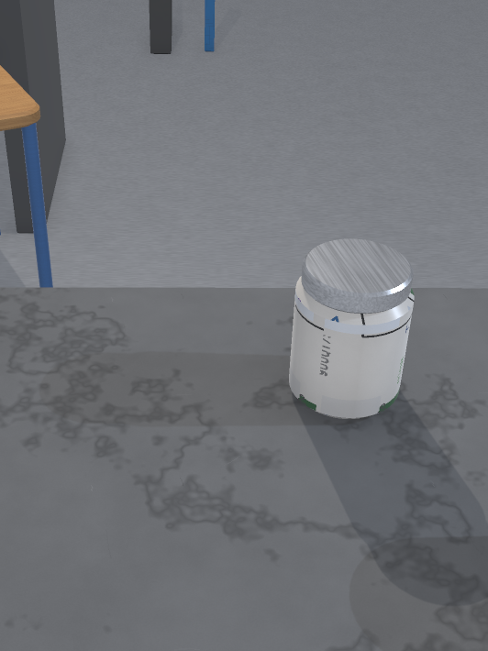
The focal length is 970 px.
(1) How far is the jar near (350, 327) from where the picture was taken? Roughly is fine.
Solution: Maybe 59 centimetres.
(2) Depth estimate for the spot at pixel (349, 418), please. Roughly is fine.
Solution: Approximately 63 centimetres.
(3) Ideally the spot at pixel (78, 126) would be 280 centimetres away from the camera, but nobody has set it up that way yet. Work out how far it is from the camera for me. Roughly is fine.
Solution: Estimated at 294 centimetres.
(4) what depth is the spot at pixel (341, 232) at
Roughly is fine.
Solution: Around 245 centimetres.
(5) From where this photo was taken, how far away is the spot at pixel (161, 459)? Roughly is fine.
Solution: 60 centimetres.
